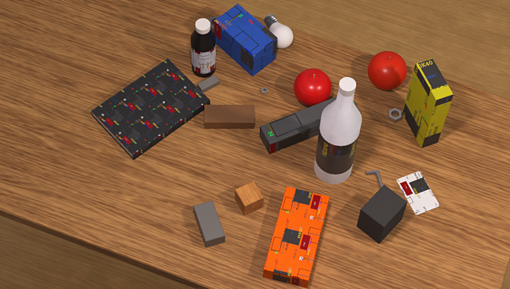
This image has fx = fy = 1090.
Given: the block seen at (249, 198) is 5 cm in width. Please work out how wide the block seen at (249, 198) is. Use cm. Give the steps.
True size = 5.0 cm (your figure)
So the width is 5.0 cm.
